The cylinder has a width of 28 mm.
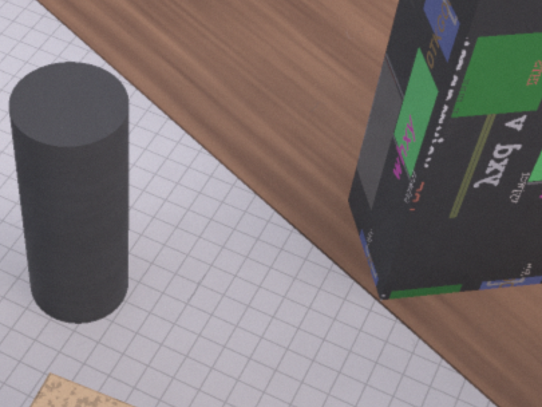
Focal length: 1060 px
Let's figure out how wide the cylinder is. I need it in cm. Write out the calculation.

Physical size: about 2.8 cm (given)
No estimate is needed, so the answer is 2.8 cm.
